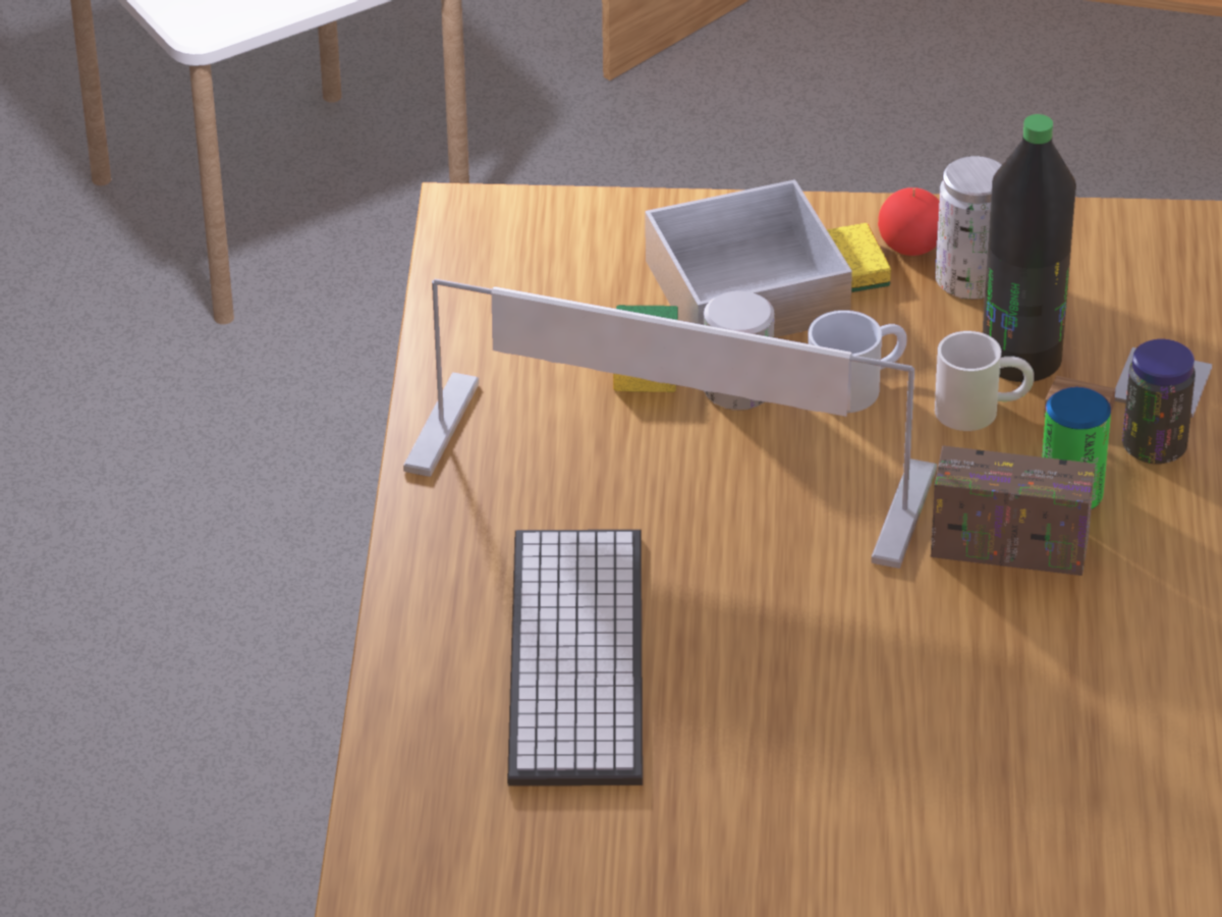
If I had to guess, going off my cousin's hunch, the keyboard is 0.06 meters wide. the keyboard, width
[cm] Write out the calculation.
Distance ≈ 390.0 cm
Opposite edges: (511, 657), (642, 657)
Size in the image = 642 - 511 = 131 px
Focal length ≈ 3940 px
True size = distance × size in the image / focal length = 390.0 × 131 / 3940 = 13.0 cm
